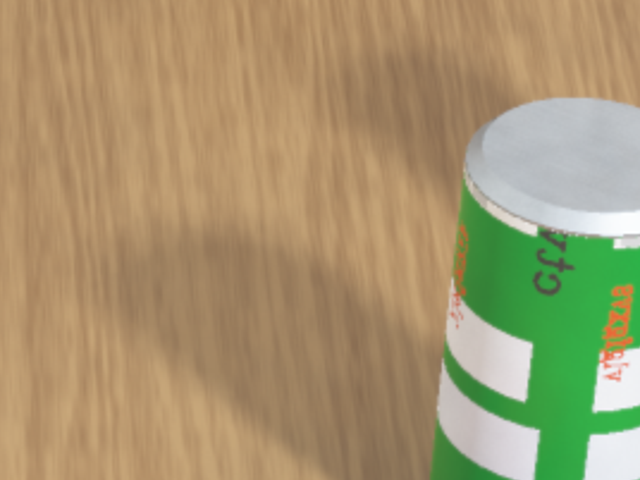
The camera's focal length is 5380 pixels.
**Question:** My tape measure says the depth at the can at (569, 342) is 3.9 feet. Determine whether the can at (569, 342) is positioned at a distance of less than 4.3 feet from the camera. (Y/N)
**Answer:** Y.

